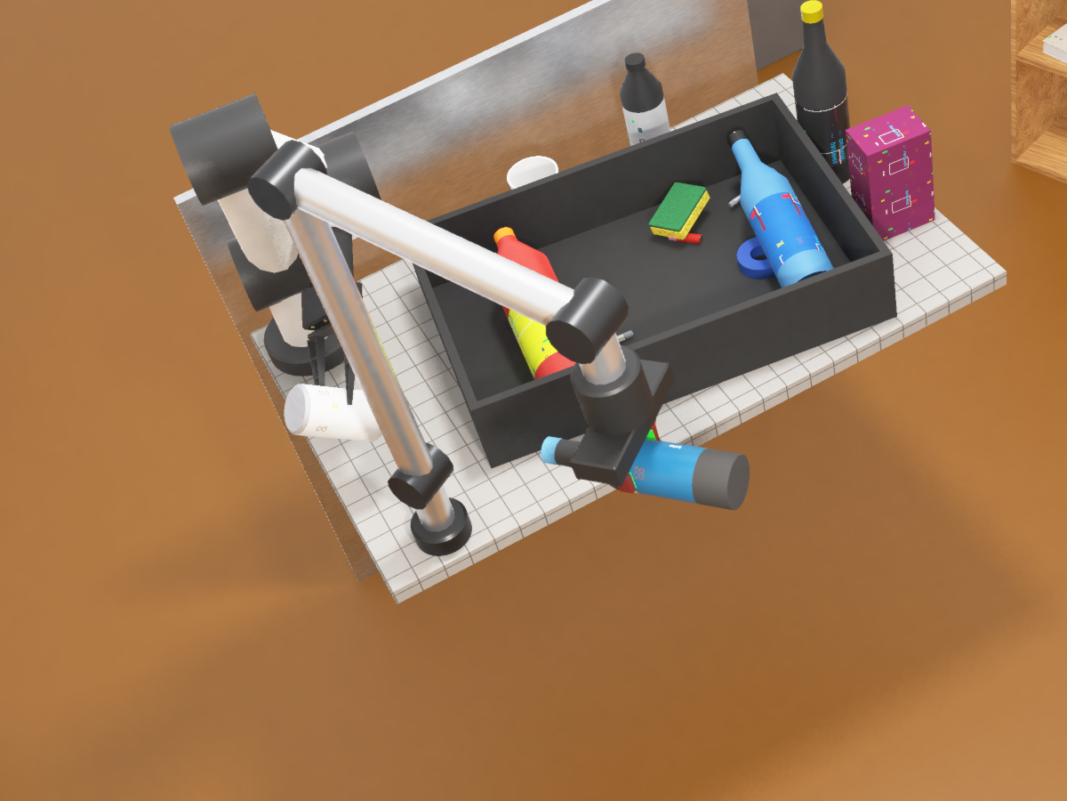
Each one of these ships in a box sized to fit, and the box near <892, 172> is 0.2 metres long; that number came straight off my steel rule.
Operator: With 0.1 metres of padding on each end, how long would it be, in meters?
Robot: 0.4
